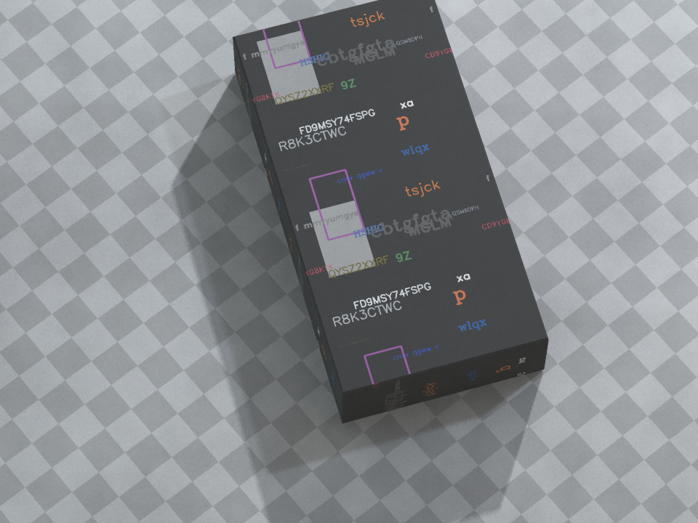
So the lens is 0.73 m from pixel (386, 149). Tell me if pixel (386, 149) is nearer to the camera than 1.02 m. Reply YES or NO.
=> YES.
